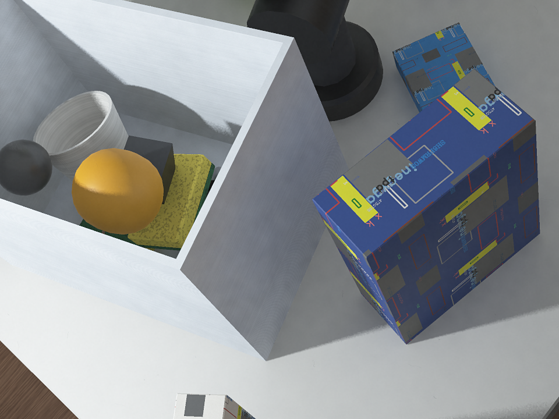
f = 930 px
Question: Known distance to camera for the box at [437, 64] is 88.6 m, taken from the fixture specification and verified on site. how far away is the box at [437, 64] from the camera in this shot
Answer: 88.6 m can't be right. It looks like about 88.6 centimeters.

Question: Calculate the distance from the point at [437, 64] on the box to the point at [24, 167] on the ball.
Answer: around 39.5 centimeters

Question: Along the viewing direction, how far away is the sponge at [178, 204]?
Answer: around 84.2 centimeters

